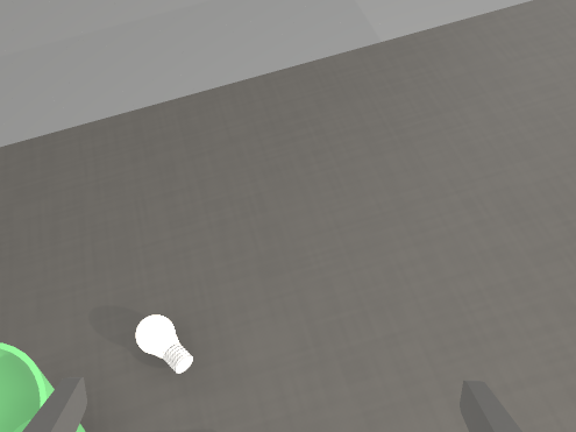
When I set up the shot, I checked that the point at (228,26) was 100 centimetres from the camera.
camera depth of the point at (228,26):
100 centimetres
